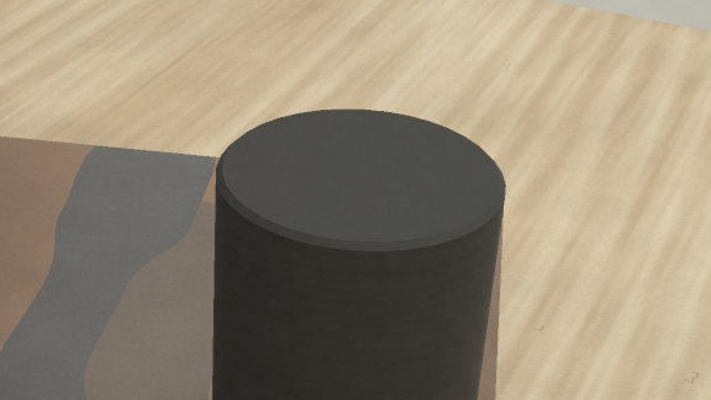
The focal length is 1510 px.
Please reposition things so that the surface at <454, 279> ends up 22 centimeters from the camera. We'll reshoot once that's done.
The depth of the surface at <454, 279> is 26.8 centimeters.
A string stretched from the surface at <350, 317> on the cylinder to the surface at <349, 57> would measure 23.4 centimeters.
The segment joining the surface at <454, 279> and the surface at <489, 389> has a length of 7.6 centimeters.
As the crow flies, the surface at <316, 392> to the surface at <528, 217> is 14.6 centimeters.
